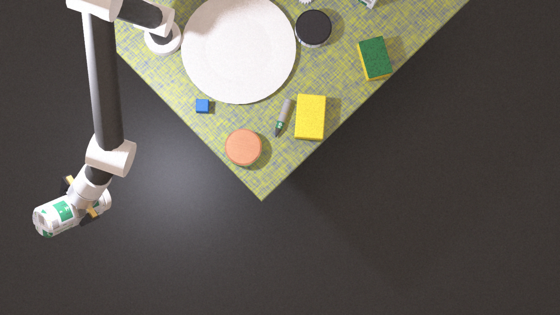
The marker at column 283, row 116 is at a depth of 1.723m.
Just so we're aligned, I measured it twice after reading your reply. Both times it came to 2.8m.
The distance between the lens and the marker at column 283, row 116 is 2.8m.
